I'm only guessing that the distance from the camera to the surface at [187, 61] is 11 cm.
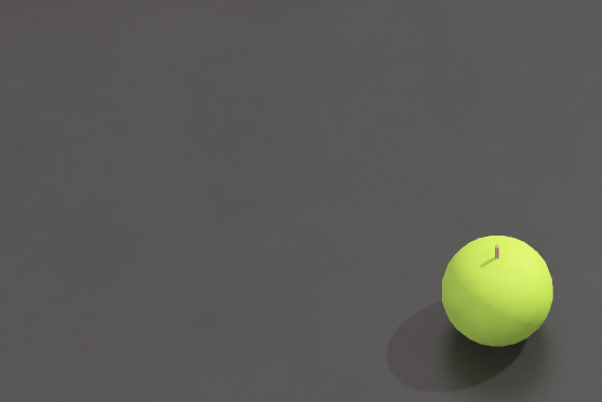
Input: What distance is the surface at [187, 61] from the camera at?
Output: 194 cm
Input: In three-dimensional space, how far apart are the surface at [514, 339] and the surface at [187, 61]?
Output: 34 cm
